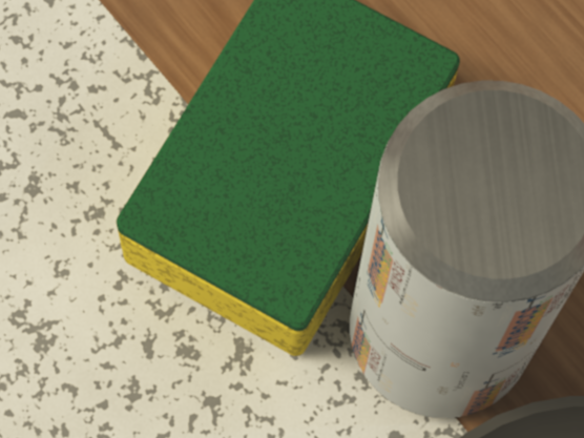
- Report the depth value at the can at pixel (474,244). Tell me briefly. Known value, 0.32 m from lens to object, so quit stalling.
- It's 0.32 m away.
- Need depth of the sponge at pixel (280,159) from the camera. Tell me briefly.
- It's 0.404 m away.
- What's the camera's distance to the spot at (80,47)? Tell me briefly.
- 0.441 m from the camera.
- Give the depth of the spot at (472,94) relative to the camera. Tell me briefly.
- 0.328 m.
